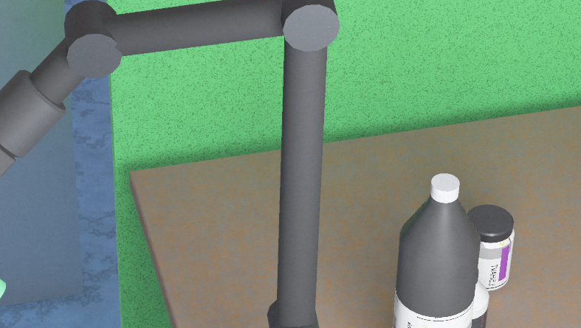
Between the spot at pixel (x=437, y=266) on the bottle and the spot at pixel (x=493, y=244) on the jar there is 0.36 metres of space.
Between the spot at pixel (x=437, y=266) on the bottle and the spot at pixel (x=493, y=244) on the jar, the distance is 0.36 metres.
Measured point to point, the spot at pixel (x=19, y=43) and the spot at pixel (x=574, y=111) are 1.44 metres apart.
